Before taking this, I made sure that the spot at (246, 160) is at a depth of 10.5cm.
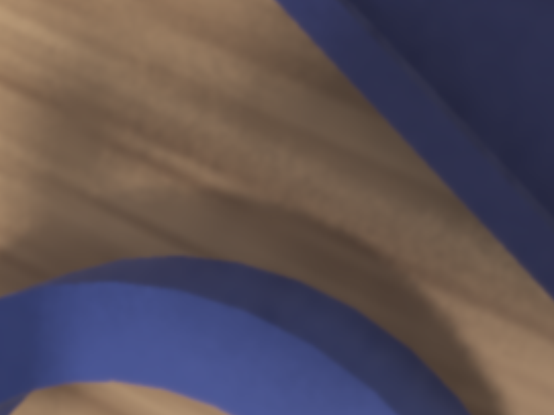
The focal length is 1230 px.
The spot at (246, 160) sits 10.5cm from the camera.
